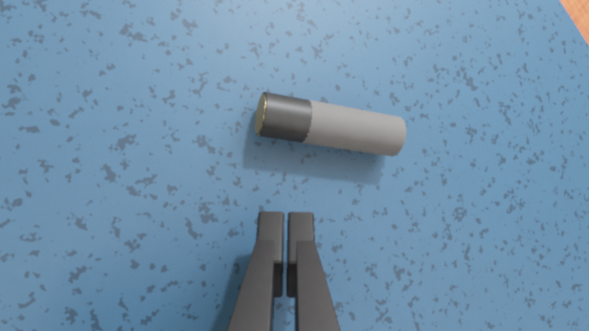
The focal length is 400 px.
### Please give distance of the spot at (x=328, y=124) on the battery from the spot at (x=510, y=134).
0.091m

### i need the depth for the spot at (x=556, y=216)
0.173m

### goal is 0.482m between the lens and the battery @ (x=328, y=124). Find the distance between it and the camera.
0.127m

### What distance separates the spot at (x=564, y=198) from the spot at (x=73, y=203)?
0.192m

